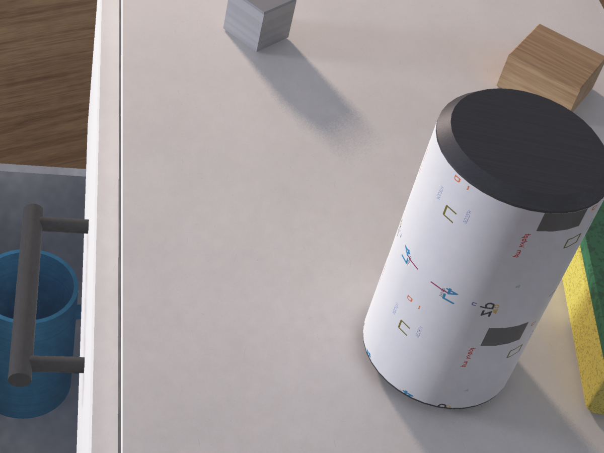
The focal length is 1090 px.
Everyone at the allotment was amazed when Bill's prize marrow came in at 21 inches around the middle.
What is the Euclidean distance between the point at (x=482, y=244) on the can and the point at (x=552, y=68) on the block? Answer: The distance is about 10 inches.
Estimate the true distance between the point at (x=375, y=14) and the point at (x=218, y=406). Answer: About 12 inches apart.
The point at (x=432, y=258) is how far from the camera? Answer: It's about 16 inches away.
